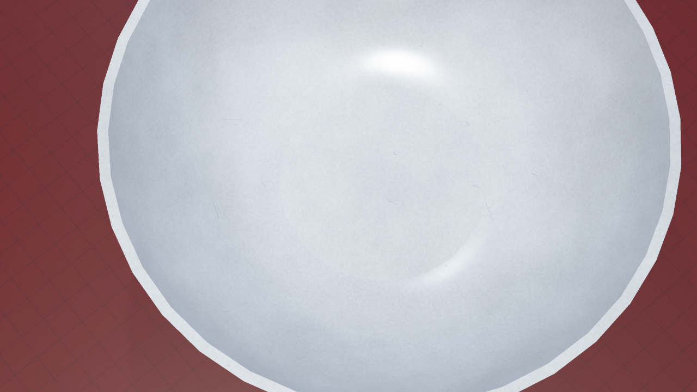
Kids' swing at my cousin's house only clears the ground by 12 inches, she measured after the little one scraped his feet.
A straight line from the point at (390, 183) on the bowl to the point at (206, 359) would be 3.1 inches long.
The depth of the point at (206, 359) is 14.3 inches.
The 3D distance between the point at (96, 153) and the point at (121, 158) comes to 2.1 inches.
